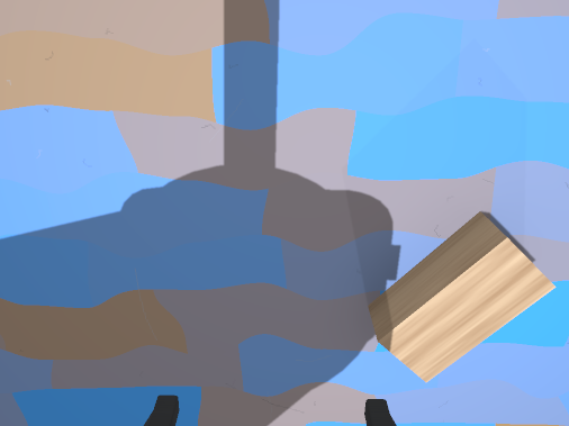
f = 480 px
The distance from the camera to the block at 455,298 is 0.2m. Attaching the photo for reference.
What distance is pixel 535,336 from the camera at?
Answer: Approx. 0.24m
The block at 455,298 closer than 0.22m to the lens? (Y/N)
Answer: Y
